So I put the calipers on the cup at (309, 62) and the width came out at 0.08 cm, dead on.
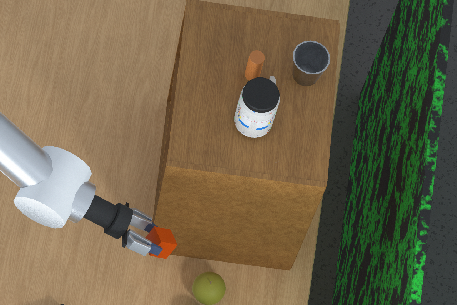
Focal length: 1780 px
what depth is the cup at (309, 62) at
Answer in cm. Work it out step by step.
0.08 cm can't be right, so I'll go by the picture.
Real size ~ 7.5 cm
Edge pixels: (292, 63), (329, 63)
Size in pixels = 329 - 292 = 37 px
Distance = focal length * real size / size in pixels = 1780 * 7.5 / 37 = 360.8 cm
